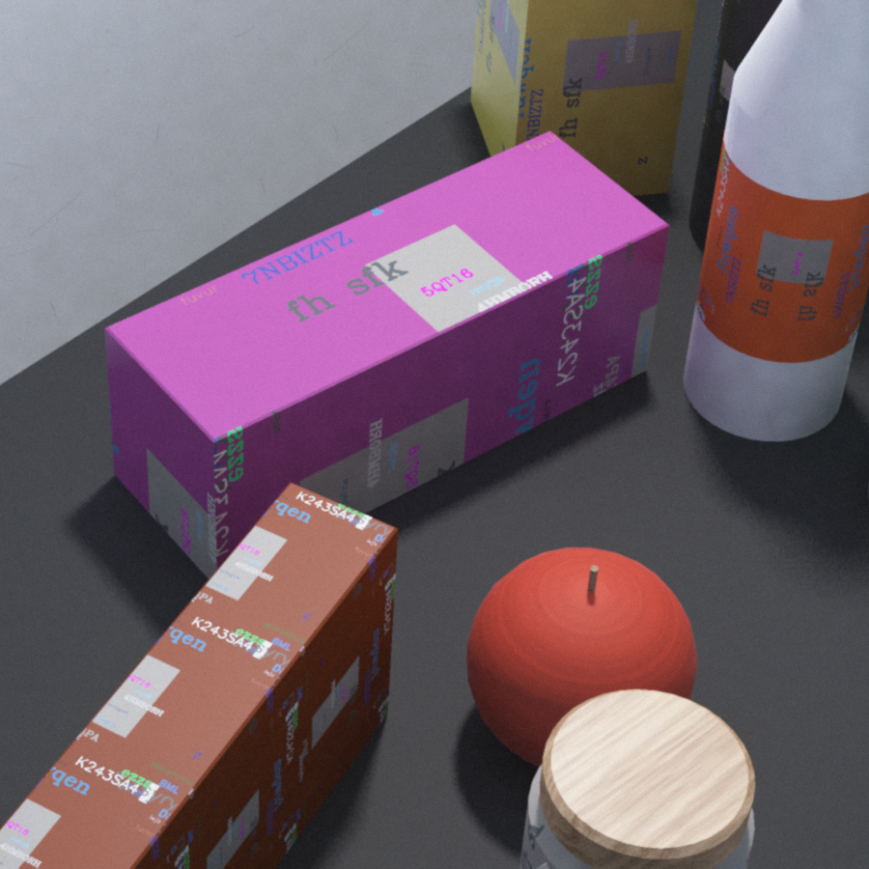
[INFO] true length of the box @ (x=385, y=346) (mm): 220
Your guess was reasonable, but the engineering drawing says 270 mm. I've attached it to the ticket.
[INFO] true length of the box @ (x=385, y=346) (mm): 270
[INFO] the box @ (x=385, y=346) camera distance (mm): 985
